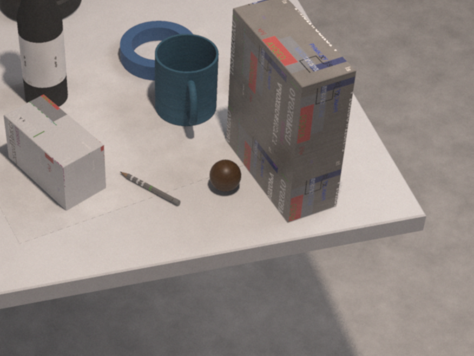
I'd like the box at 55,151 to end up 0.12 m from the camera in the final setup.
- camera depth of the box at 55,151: 1.37 m
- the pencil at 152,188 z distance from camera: 1.41 m
